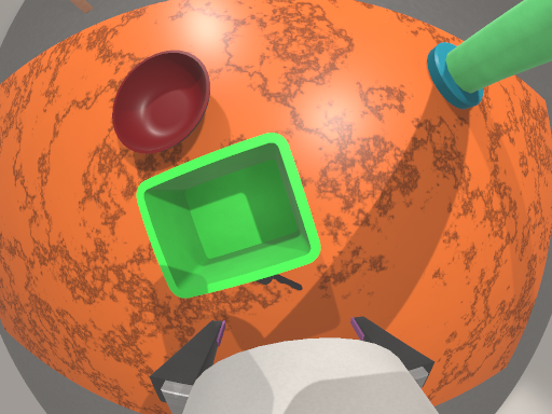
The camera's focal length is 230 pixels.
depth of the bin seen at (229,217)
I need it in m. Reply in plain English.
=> Estimated at 0.202 metres.
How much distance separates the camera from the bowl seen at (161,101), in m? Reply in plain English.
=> Estimated at 0.191 metres.
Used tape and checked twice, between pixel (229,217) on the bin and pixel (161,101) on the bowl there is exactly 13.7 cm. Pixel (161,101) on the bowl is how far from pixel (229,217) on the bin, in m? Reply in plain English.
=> 0.137 metres
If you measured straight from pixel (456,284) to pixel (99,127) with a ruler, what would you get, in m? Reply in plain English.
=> I get 0.477 metres.
